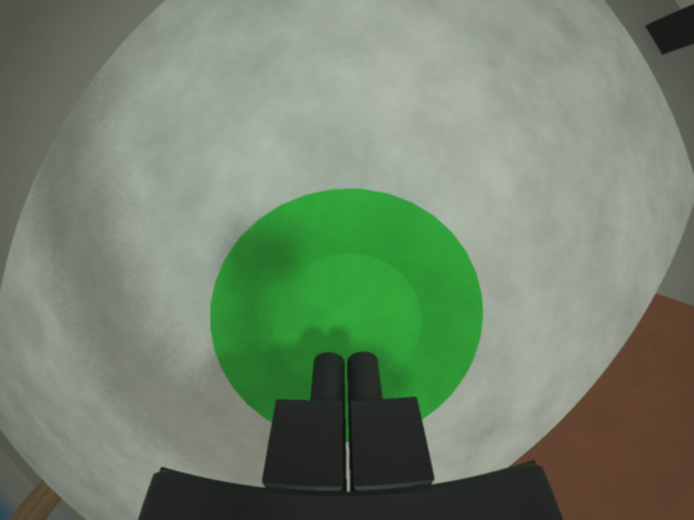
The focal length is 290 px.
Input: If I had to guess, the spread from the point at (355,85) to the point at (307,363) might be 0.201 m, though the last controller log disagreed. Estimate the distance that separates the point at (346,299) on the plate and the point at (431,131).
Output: It comes to 0.109 m.
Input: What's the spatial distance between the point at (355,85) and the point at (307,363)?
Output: The distance is about 0.168 m.
